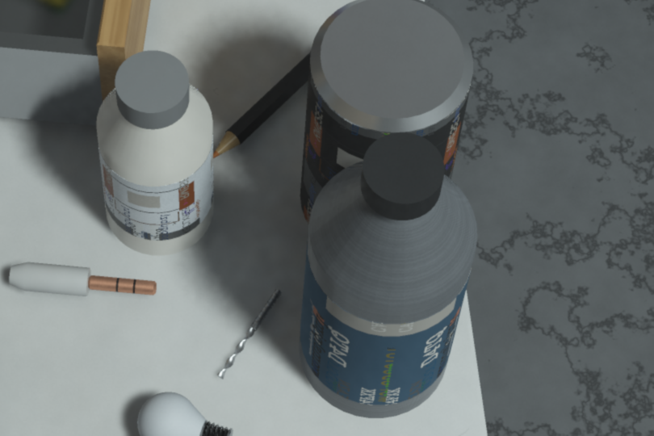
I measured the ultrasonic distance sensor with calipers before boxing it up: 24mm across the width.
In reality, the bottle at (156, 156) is 47mm wide.
